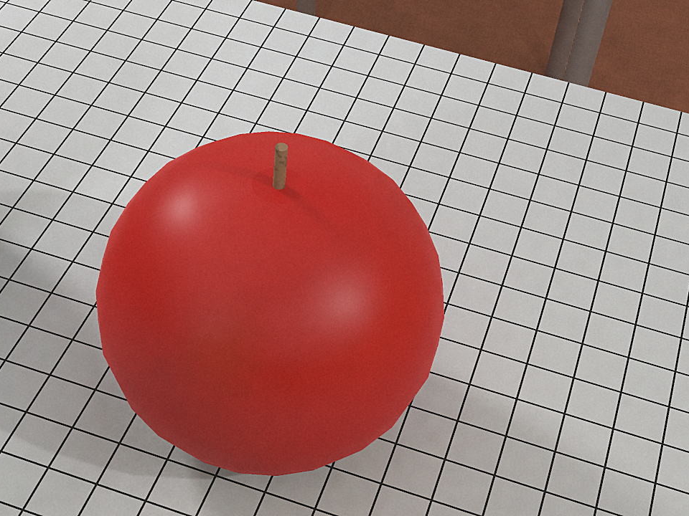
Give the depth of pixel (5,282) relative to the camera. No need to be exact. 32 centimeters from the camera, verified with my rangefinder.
32 centimeters
